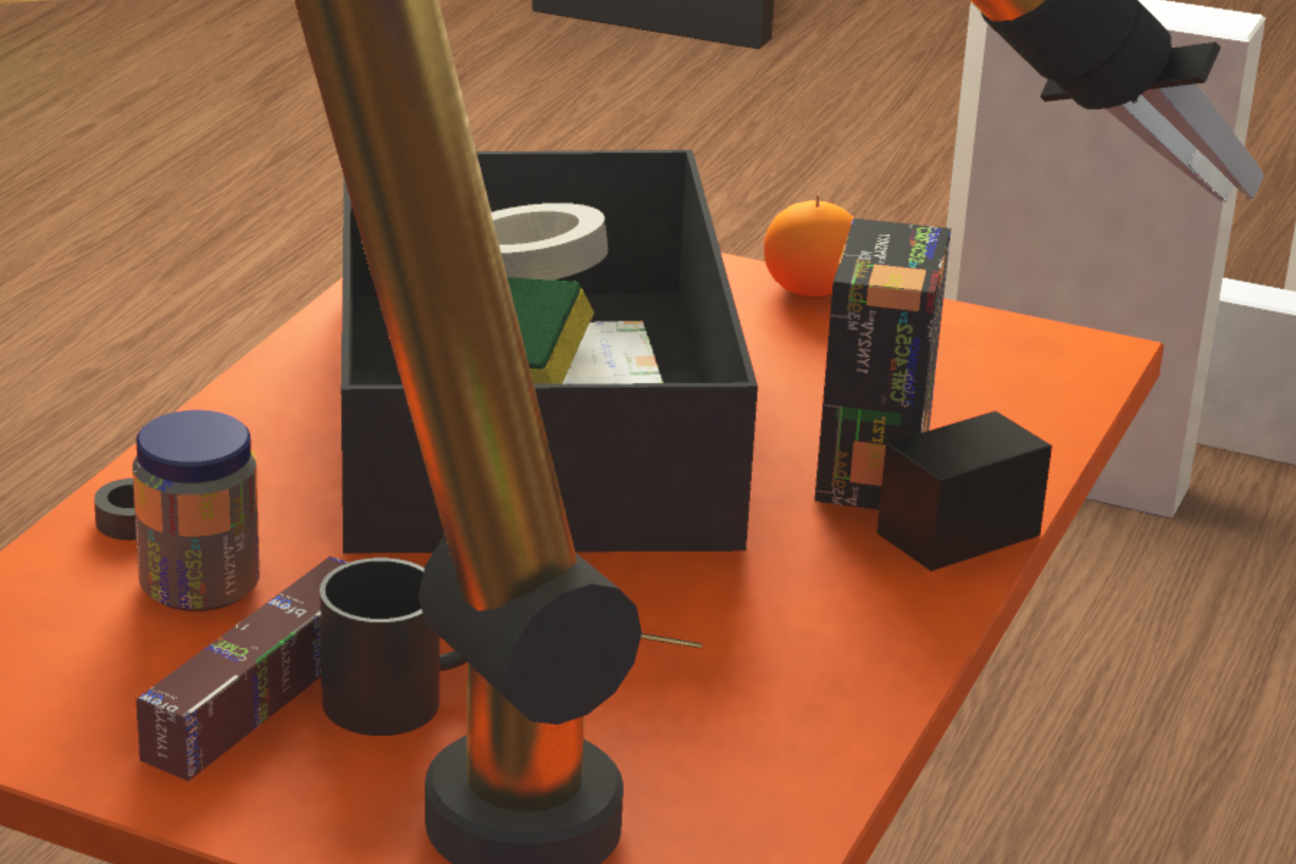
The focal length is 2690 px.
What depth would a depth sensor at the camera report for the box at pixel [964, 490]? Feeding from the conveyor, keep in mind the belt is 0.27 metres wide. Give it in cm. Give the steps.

Actual span: about 11.2 cm
Endpoints: (878, 516), (1049, 465)
Apparent span = sqrt((1049 - 878)^2 + (516 - 465)^2) = 178 px
Depth = focal length * actual span / apparent span = 2690 * 11.2 / 178 = 169.3 cm
